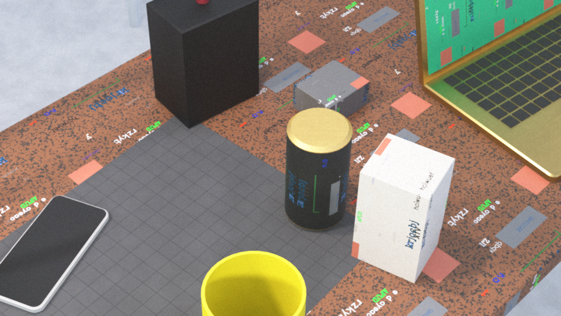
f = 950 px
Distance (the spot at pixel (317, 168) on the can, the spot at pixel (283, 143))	17.1 cm
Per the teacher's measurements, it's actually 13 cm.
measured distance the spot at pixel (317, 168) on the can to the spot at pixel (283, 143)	13 cm
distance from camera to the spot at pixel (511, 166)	82.7 cm
